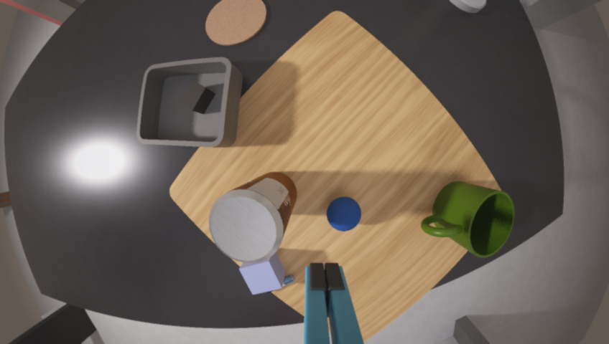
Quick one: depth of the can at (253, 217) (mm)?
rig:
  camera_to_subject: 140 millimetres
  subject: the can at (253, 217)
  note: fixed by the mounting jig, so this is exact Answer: 140 millimetres
